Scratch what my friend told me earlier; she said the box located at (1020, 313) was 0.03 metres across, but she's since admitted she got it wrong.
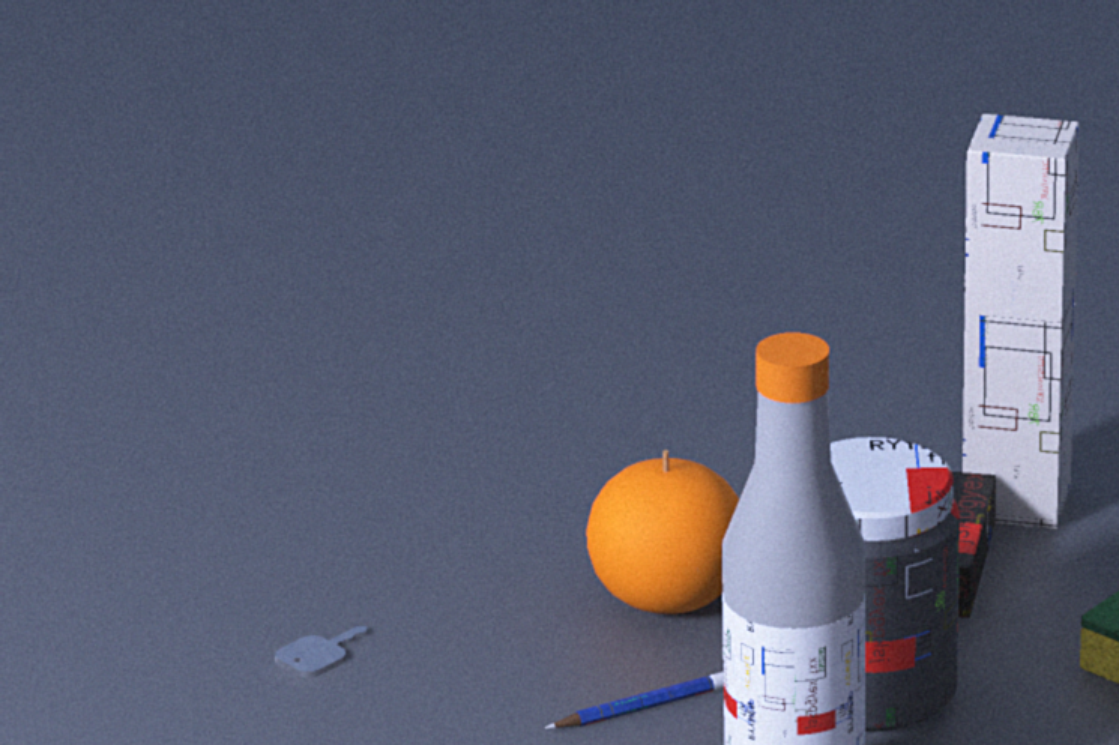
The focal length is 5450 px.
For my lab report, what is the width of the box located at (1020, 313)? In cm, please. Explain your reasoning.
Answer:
Distance from the camera ≈ 252.7 cm
Edge pixels: (964, 320), (1072, 322)
Apparent size = √((1072 - 964)² + (322 - 320)²) = 108 px
Physical size = distance from the camera · apparent size / focal length = 252.7 · 108 / 5450 = 5.0 cm
